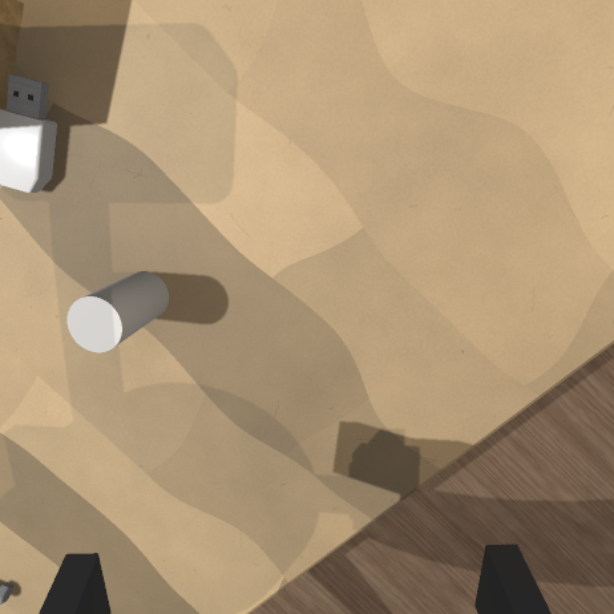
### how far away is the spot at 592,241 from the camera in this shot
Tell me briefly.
6.8 in from the camera.

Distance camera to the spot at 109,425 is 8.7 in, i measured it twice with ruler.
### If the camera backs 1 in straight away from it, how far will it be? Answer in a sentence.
That would be 9.7 in.

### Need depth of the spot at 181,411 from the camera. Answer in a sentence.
The depth is 8.4 in.

